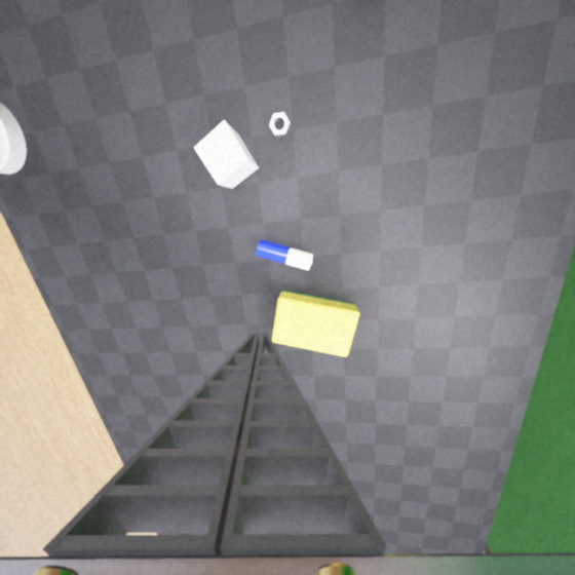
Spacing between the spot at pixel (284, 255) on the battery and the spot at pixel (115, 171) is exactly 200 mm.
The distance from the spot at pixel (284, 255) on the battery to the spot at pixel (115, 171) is 200 mm.
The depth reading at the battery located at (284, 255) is 217 mm.
